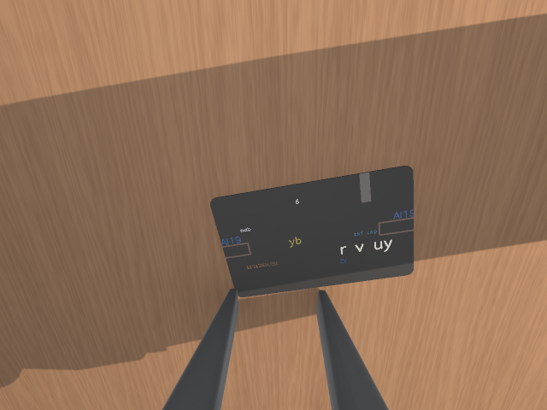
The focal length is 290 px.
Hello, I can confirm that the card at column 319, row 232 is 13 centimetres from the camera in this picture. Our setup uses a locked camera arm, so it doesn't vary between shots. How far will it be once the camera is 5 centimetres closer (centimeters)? 8 centimetres
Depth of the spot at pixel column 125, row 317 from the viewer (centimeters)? 15.3 centimetres
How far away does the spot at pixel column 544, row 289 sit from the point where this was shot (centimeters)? 14 centimetres
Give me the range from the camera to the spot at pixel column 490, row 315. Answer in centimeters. 14.7 centimetres
